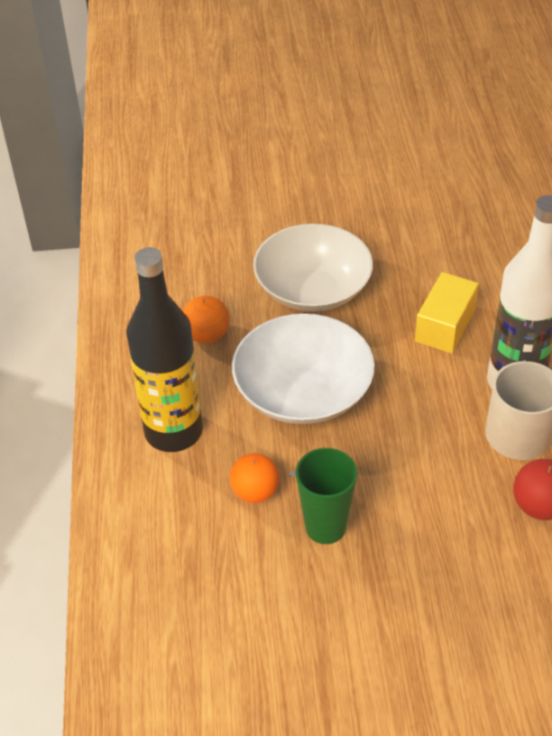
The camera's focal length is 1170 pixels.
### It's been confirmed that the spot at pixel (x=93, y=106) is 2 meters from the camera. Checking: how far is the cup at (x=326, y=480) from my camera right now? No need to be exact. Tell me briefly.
The scene depth at the cup at (x=326, y=480) is 1.4 meters.

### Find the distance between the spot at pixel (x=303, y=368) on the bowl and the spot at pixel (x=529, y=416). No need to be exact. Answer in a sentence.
A string stretched from the spot at pixel (x=303, y=368) on the bowl to the spot at pixel (x=529, y=416) would measure 0.3 meters.

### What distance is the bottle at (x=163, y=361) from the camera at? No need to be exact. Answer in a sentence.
Along the camera's viewing axis, the bottle at (x=163, y=361) is 1.4 meters out.

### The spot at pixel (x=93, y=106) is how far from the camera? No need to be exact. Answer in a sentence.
The range from the camera to the spot at pixel (x=93, y=106) is 2 meters.

